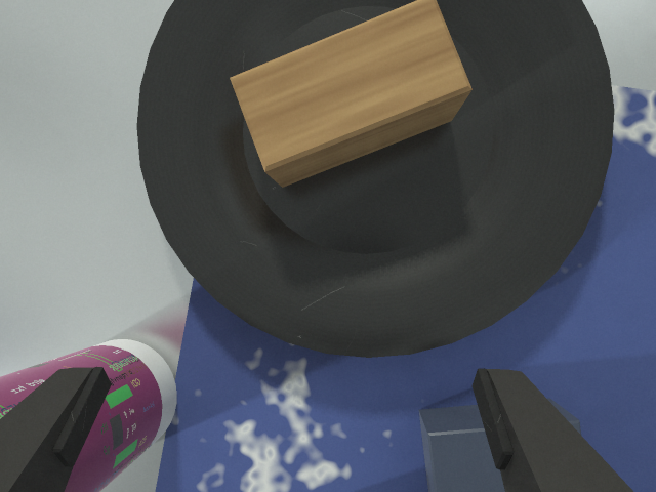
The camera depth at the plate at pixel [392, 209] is 191mm.
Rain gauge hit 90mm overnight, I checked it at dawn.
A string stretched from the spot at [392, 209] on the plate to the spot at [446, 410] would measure 89mm.
